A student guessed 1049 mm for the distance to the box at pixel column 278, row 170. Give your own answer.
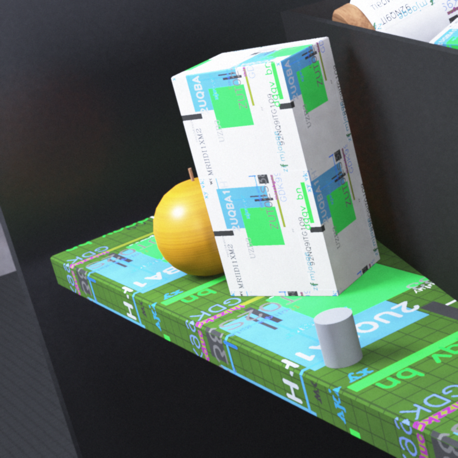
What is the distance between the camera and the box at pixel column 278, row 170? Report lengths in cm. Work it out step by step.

Actual size ≈ 11.1 cm
Opposite edges: (203, 192), (356, 157)
Apparent size = √((356 − 203)² + (192 − 157)²) = 157 px
Focal length ≈ 1170 px
Distance from the camera = focal length × actual size / apparent size = 1170 × 11.1 / 157 = 82.7 cm
